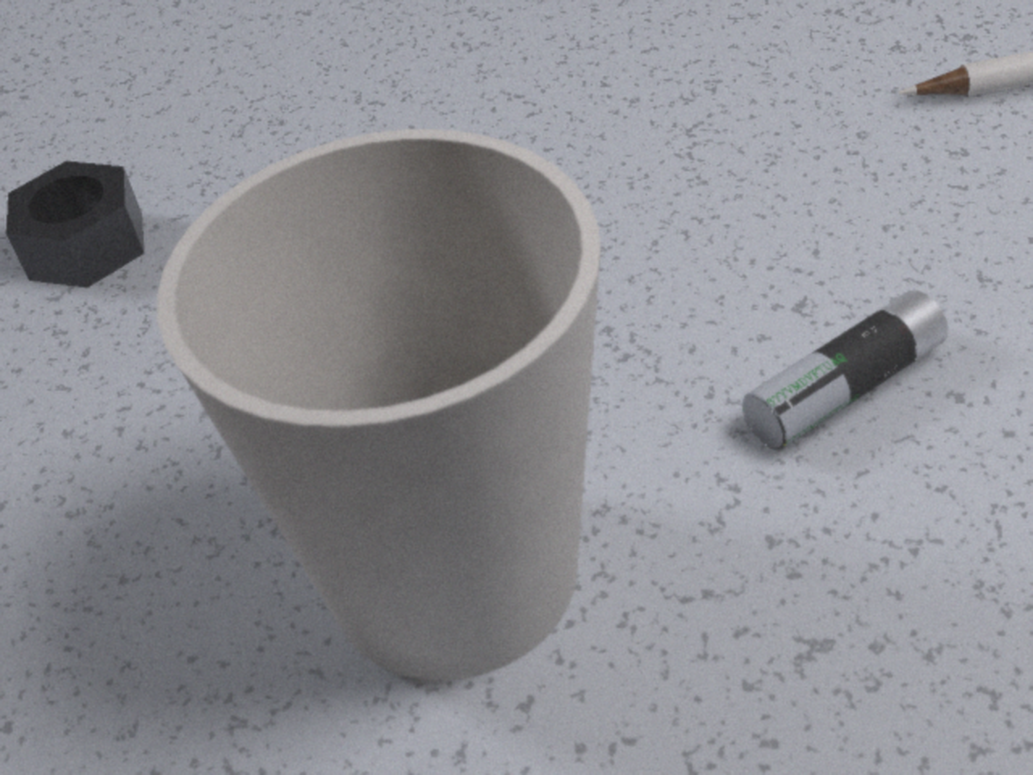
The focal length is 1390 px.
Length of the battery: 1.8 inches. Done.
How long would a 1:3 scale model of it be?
0.6 inches.
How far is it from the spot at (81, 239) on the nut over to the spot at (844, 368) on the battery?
About 7 inches.
